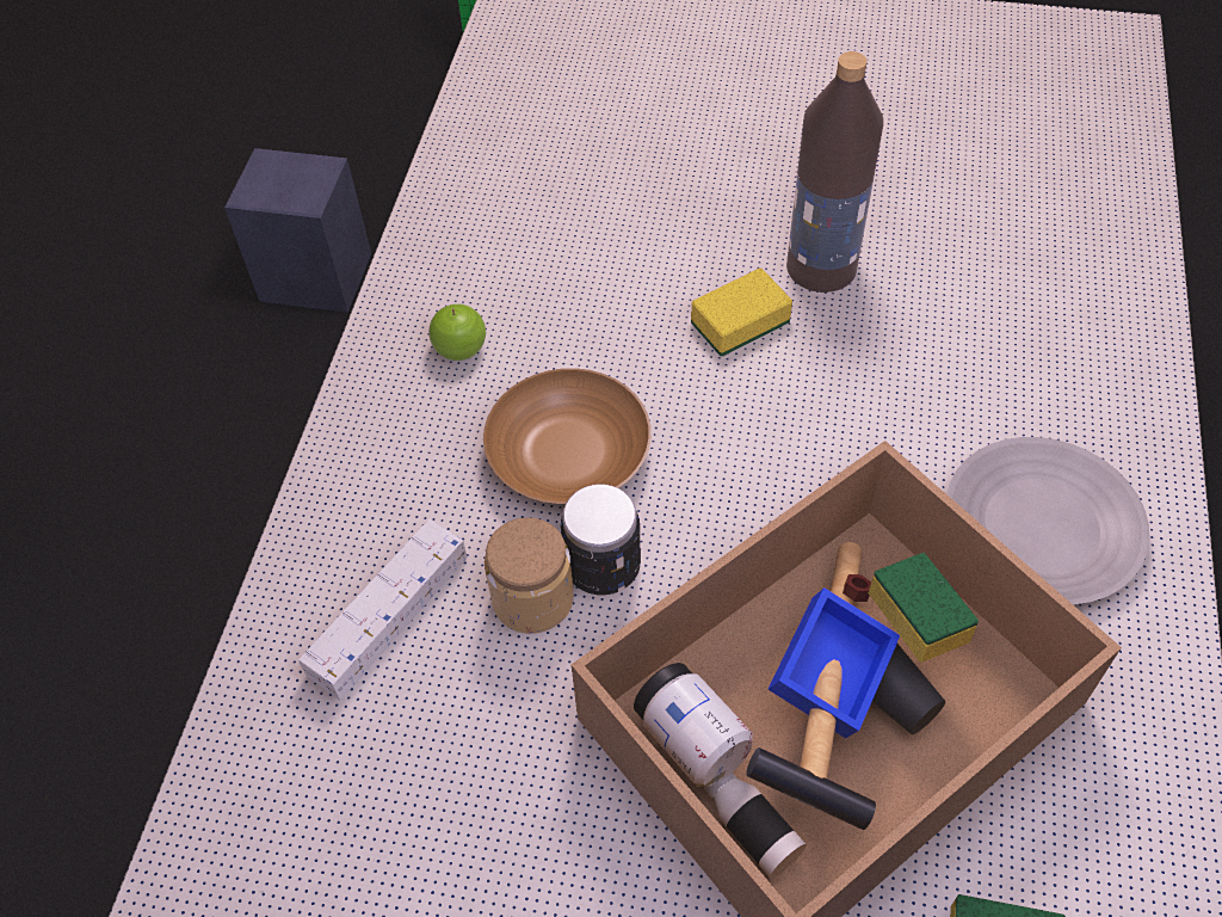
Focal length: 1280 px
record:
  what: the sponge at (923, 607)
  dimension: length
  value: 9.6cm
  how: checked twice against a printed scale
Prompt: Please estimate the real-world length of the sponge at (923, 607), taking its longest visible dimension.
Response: 9.6cm

